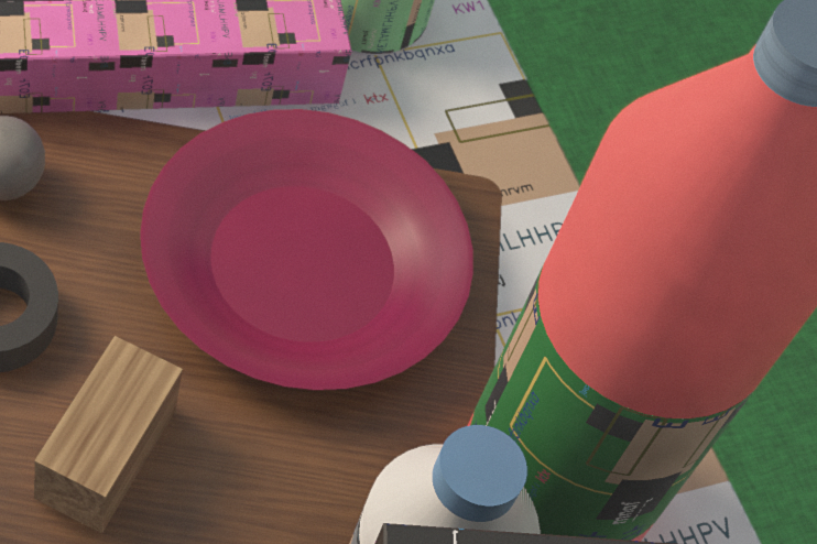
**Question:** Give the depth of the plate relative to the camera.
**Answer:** 31 in

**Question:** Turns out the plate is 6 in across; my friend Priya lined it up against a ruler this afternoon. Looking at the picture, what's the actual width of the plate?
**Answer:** 6 in

